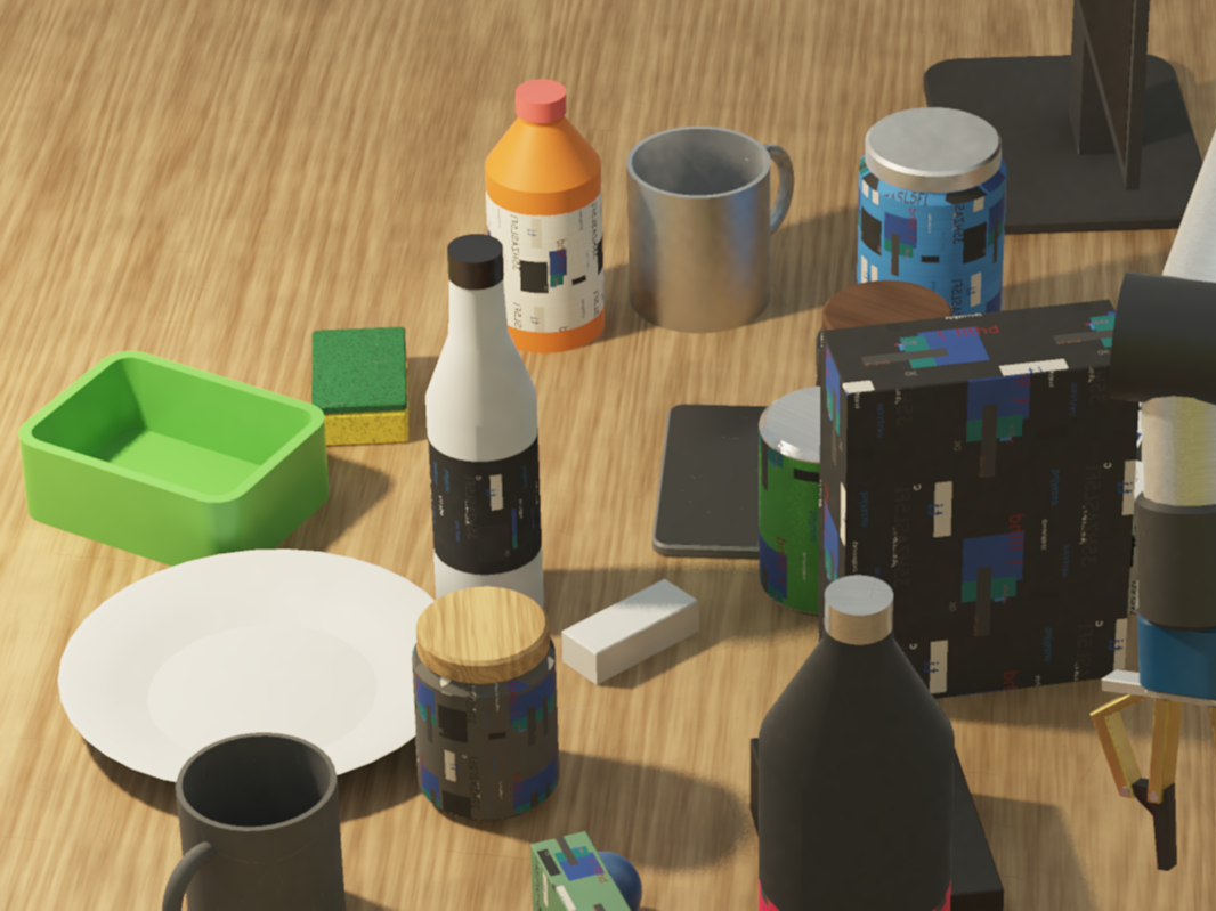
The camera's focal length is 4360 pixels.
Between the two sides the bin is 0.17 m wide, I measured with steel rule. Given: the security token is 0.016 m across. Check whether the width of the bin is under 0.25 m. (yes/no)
Yes

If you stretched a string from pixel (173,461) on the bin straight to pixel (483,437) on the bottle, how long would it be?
I get 0.28 m.

